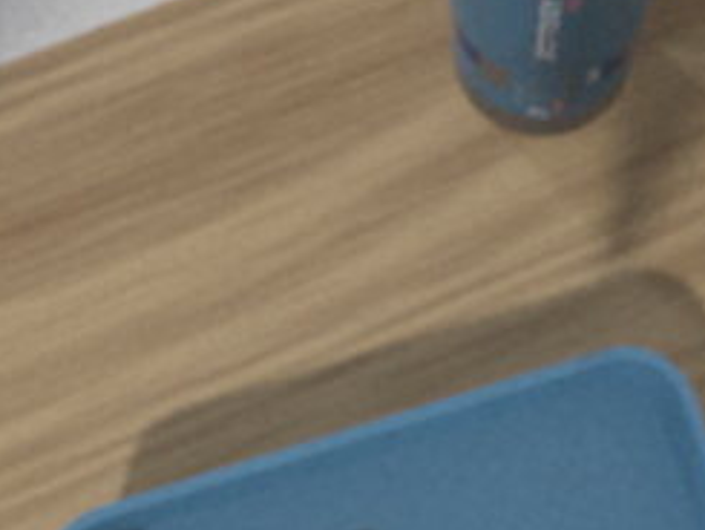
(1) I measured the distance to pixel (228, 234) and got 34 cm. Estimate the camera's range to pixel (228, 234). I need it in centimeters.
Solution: 34 cm.
